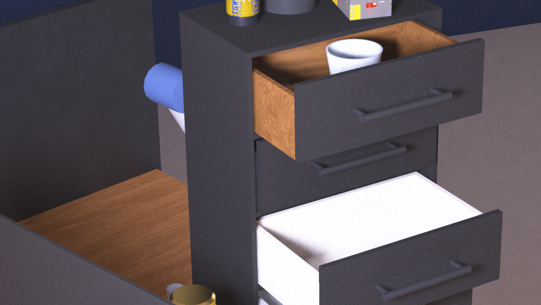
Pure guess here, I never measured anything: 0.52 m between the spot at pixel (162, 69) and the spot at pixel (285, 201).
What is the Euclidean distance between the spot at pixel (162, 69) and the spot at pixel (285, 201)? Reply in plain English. Straight line: 0.57 m.
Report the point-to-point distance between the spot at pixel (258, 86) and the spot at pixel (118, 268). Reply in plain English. Looks like 0.86 m.
